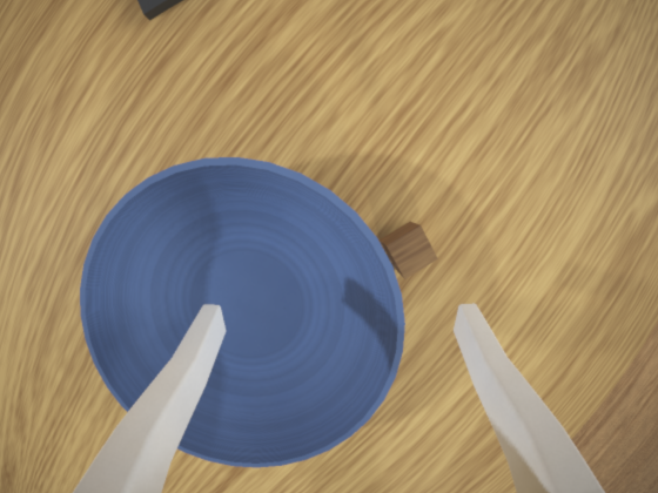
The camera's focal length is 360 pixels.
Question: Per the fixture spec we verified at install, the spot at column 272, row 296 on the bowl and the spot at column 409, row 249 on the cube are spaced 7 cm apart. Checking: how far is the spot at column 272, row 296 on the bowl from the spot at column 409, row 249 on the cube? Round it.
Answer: 7 cm

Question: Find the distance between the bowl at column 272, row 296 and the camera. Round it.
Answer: 18 cm

